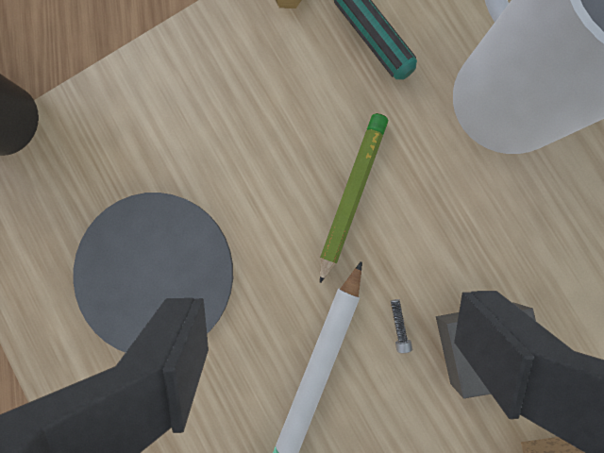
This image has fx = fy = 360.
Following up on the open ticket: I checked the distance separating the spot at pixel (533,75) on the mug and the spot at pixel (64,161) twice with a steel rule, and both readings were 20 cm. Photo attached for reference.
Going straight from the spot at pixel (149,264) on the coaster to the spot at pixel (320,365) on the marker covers 9.1 cm.
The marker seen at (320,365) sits 15.5 cm from the camera.
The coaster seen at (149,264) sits 17 cm from the camera.
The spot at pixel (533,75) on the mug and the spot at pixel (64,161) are 20 cm apart.
